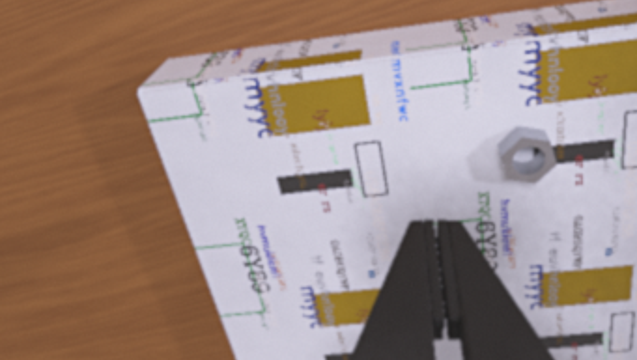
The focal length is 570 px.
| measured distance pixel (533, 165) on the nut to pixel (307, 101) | 78 millimetres |
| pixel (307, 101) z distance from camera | 187 millimetres |
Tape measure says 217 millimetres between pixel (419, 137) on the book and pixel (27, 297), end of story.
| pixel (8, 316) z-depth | 308 millimetres |
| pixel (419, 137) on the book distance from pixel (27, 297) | 217 millimetres |
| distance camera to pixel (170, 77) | 203 millimetres |
